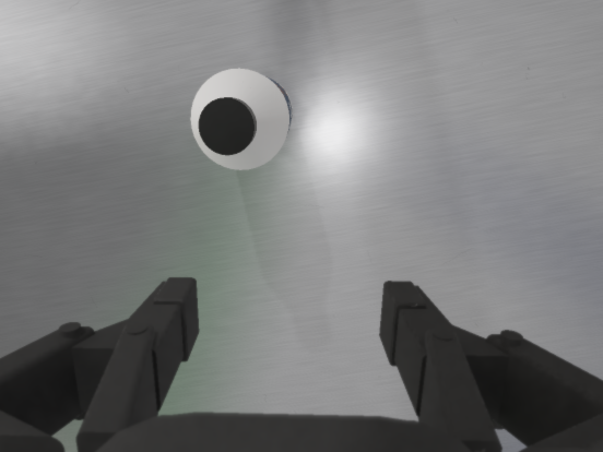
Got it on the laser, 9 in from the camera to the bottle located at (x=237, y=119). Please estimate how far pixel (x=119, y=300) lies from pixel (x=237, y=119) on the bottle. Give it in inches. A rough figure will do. 12 in.
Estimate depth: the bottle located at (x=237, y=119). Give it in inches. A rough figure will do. 9 in.
